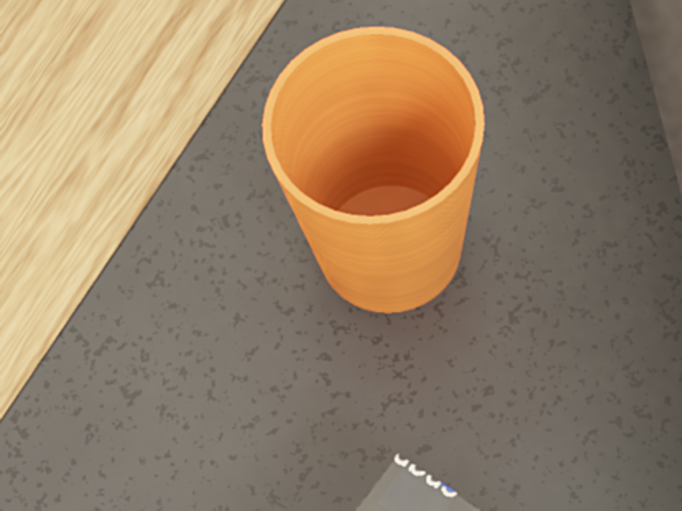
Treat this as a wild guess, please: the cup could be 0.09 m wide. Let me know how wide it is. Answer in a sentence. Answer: I'd estimate 0.08 m.
